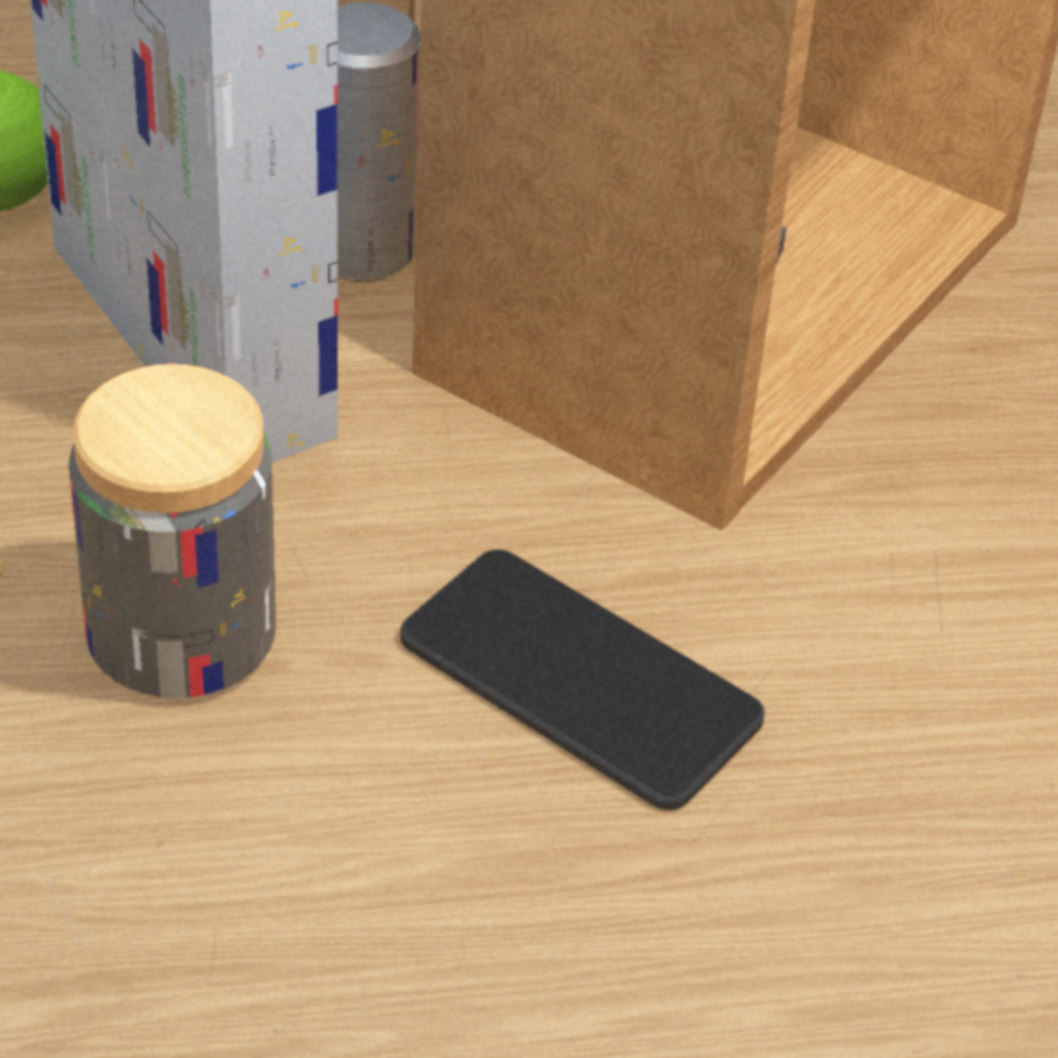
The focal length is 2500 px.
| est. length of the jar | 13.7 cm |
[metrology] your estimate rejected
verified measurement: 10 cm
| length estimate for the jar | 10 cm |
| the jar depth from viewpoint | 70.4 cm |
